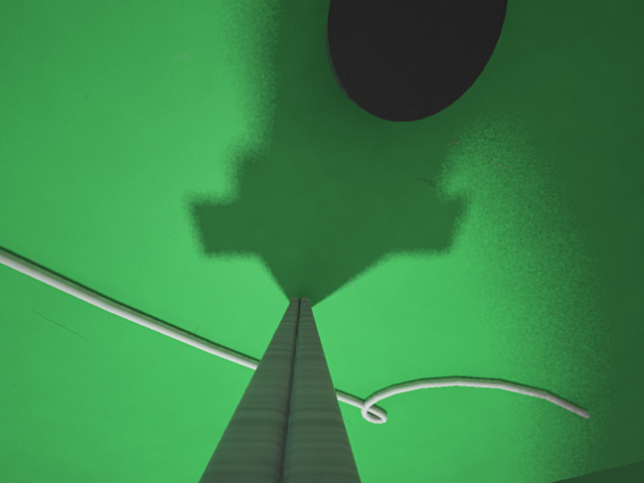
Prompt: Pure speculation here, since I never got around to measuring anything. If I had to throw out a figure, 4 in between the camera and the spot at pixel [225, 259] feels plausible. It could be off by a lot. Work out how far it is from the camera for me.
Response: 4.6 in

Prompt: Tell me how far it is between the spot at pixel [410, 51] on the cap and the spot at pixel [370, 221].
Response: 2.3 in

